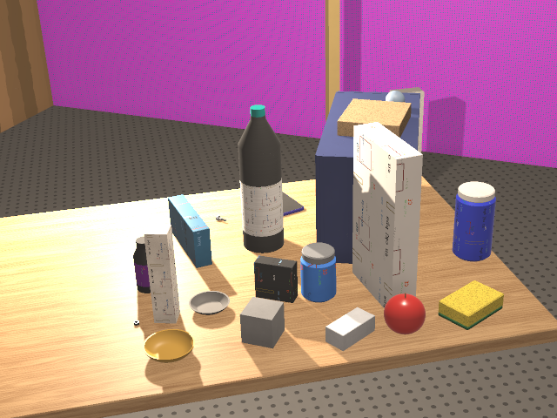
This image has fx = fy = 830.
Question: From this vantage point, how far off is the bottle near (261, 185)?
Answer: Its depth is about 169 cm.

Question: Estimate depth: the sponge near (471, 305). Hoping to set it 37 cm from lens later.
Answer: That's 150 cm.

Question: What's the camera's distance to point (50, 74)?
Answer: I'd say 506 cm.

